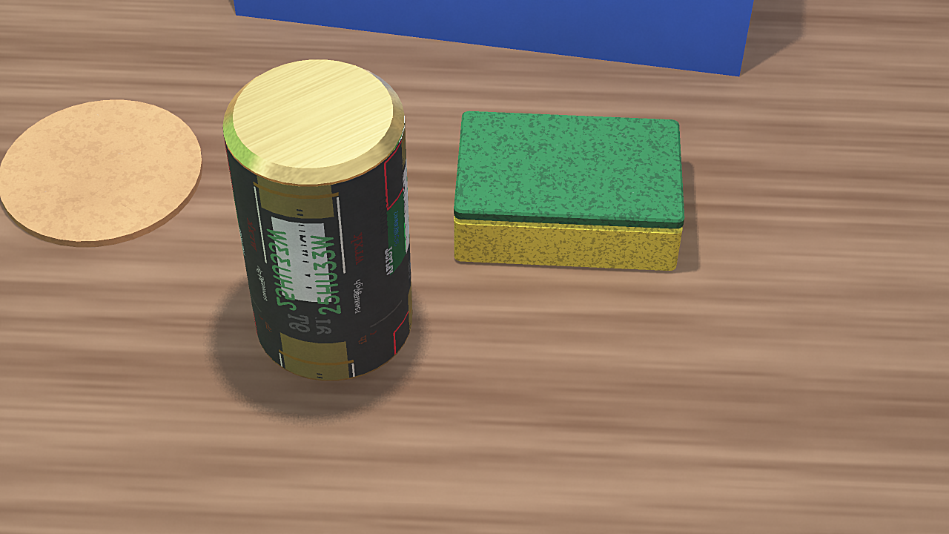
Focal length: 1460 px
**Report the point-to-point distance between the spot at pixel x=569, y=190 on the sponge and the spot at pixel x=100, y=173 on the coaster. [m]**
0.219 m

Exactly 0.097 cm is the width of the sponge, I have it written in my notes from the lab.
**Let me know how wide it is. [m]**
That 0.097 cm doesn't fit this picture. I'd estimate 0.097 m.

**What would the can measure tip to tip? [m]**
0.132 m

